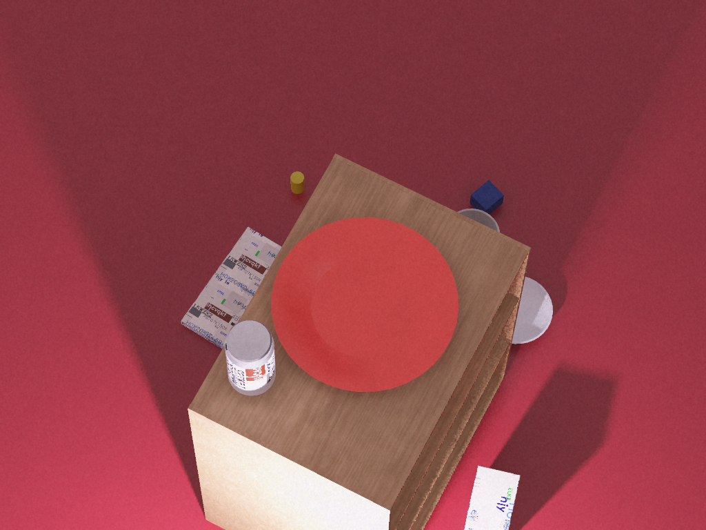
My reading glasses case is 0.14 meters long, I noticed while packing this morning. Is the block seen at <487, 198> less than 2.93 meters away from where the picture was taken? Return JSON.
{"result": false}
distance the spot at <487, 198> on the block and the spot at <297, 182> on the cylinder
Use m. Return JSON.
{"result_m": 0.3}
